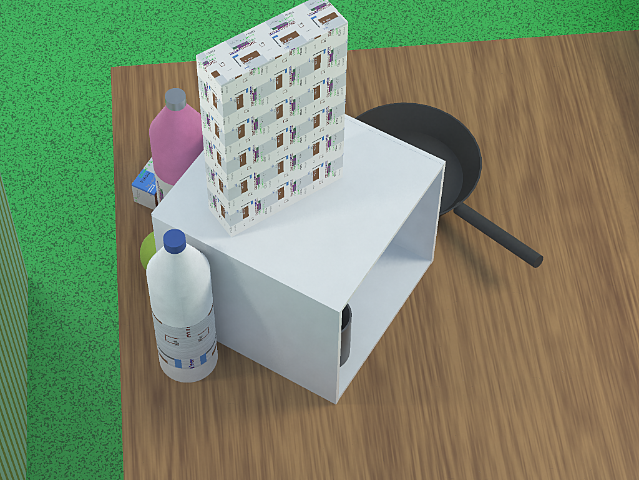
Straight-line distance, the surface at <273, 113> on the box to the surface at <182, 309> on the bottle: 32 centimeters.
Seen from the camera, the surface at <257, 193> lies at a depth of 205 centimeters.
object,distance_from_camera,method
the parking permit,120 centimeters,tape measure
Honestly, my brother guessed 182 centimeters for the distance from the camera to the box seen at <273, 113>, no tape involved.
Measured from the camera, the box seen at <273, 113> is 194 centimeters away.
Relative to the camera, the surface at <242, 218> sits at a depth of 208 centimeters.
